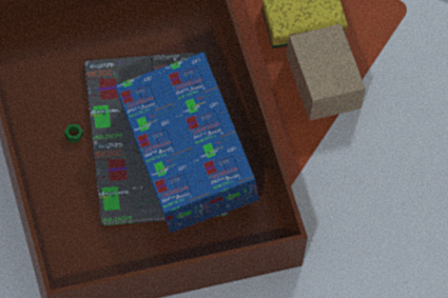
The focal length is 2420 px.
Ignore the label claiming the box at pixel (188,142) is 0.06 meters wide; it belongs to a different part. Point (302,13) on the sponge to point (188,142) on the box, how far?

0.26 meters

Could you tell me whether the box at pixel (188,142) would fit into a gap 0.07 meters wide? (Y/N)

N

